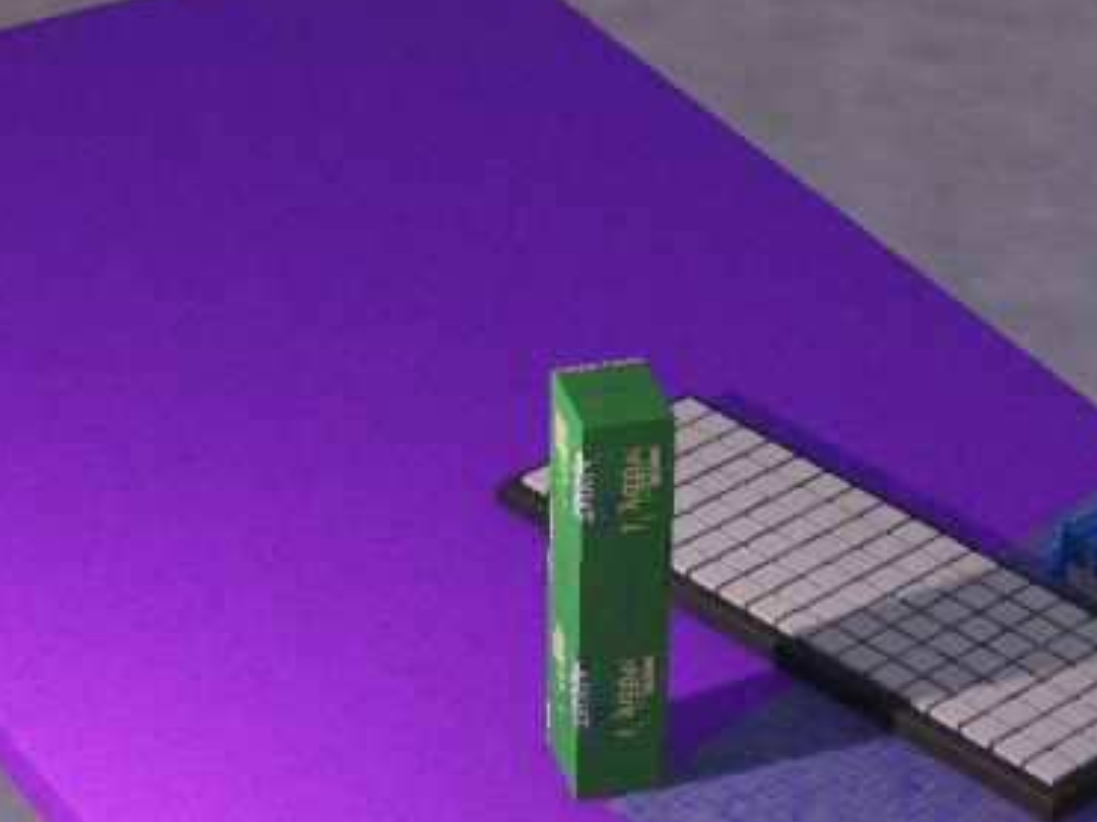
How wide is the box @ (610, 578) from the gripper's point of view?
0.05 m
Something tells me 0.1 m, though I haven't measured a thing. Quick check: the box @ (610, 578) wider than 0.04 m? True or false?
true
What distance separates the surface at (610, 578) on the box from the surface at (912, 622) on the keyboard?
0.21 m
